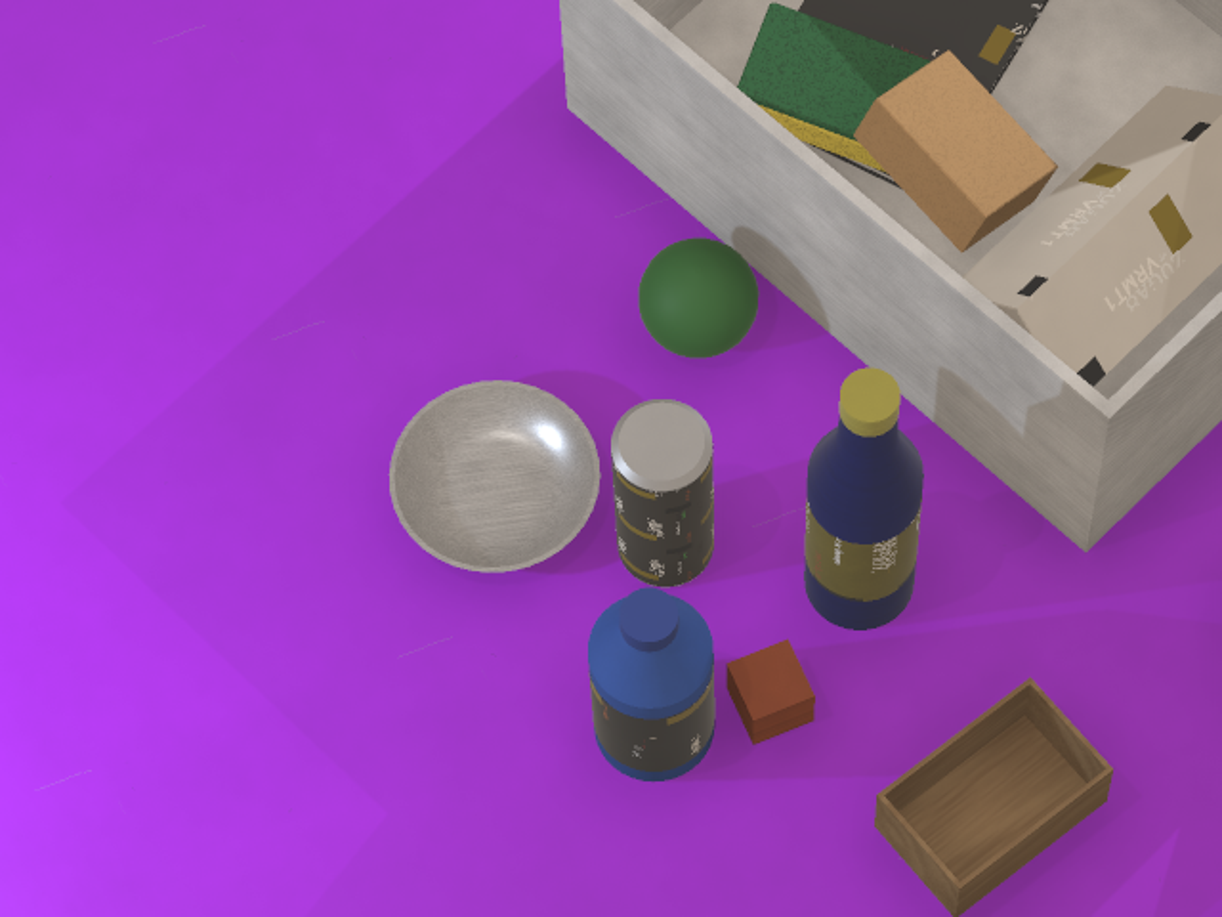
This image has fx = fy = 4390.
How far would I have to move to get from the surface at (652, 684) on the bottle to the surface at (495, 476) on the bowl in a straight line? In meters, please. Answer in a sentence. Measured in 3D, the distance from the surface at (652, 684) on the bottle to the surface at (495, 476) on the bowl is 0.22 m.
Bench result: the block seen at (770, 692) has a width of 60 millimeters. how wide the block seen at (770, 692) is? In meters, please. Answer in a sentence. In reality, the block seen at (770, 692) is 0.06 m wide.
